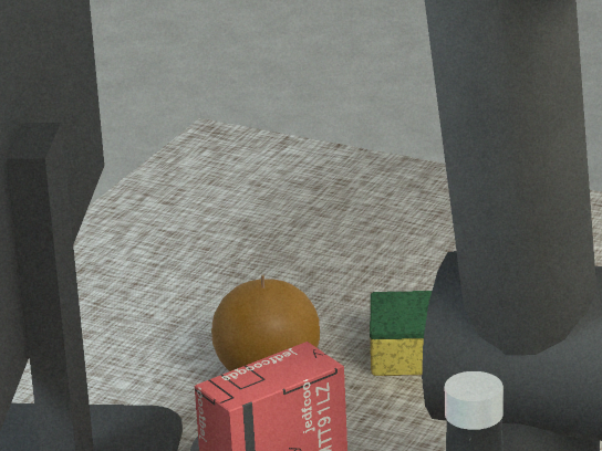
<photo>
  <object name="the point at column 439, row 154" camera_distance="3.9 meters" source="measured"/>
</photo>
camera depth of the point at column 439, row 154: 3.9 meters
